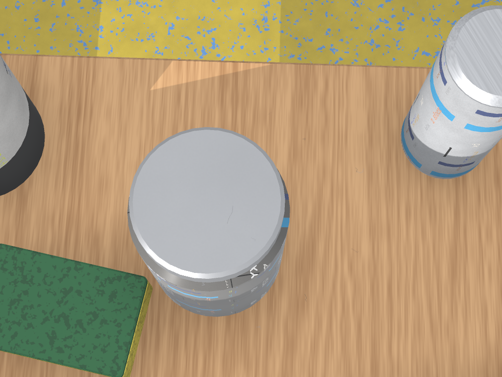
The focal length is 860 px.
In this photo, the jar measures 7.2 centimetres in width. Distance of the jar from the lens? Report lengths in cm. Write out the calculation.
Physical size = 7.2 cm (from the question)
Endpoints: (146, 263), (280, 174)
Apparent size = √((280 − 146)² + (263 − 174)²) = 161 px
Depth = focal length × physical size ÷ apparent size = 860 × 7.2 ÷ 161 = 38.5 cm
